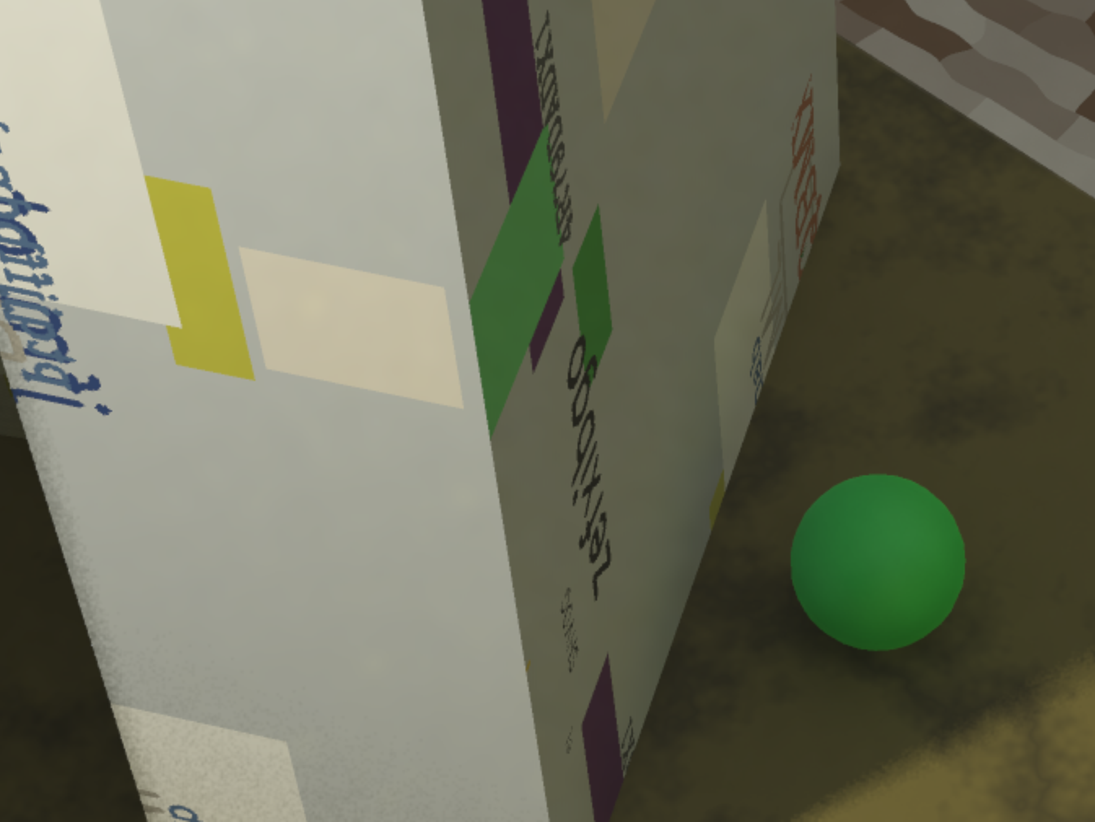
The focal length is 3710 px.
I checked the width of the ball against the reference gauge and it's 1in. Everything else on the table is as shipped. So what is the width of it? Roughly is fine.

1in

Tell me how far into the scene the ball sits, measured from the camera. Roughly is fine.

Approx. 21in

